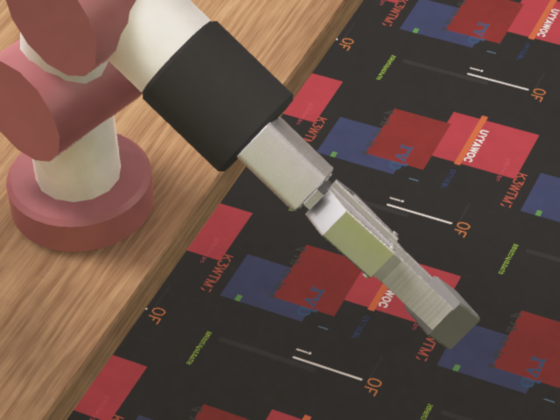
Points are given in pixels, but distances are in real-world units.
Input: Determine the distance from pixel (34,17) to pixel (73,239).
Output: Roughly 10.5 inches in a straight line.
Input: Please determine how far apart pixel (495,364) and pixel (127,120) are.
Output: It's about 36.7 inches.
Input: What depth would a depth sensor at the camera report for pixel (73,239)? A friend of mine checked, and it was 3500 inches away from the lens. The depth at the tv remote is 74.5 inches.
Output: 3500 inches can't be right. It looks like about 56.8 inches.
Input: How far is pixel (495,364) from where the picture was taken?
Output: Looks like 93.1 inches.
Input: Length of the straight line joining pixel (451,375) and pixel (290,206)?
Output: My estimate is 47.1 inches.
